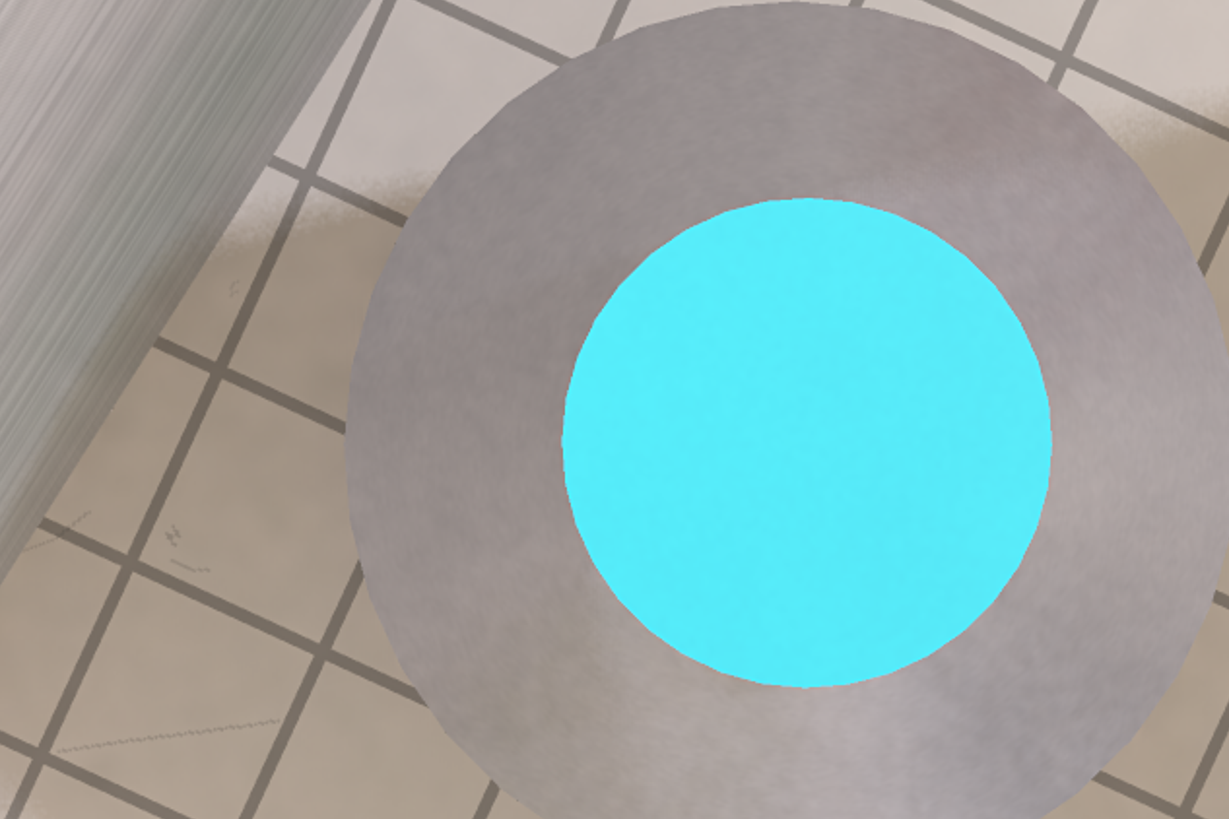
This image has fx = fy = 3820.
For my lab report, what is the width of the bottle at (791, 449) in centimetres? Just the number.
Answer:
6.3
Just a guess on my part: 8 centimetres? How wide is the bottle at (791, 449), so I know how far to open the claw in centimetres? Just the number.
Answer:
6.3
